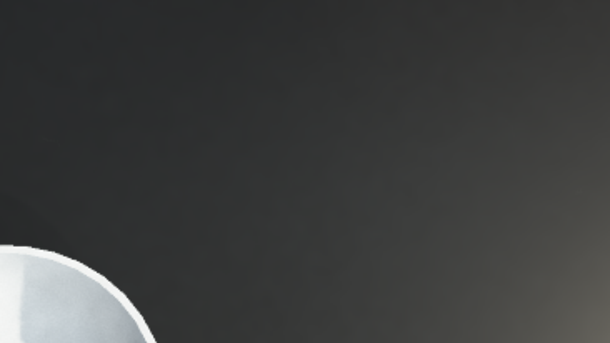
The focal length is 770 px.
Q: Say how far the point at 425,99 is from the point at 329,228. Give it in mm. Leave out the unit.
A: 92
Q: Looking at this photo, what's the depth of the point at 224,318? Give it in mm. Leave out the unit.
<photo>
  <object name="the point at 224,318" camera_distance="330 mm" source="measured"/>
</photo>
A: 330
